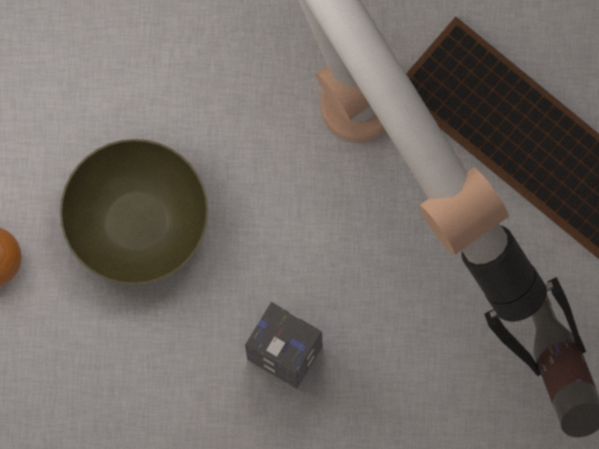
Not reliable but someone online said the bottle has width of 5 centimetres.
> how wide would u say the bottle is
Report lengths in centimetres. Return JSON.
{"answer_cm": 6}
